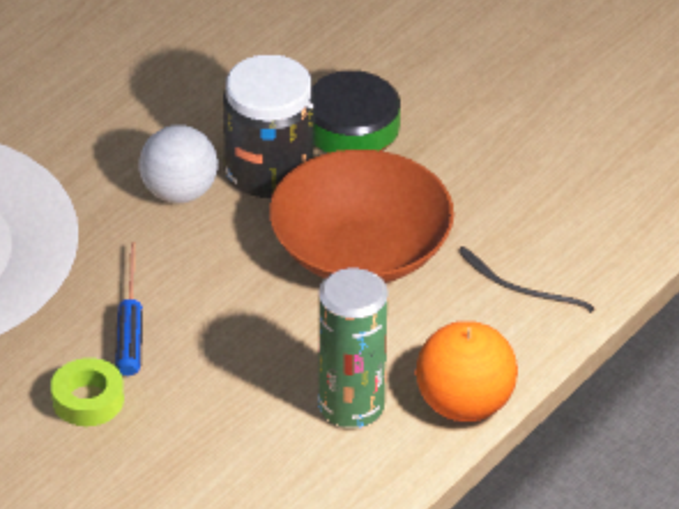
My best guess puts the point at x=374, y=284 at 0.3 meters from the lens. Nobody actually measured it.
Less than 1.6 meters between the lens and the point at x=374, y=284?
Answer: No
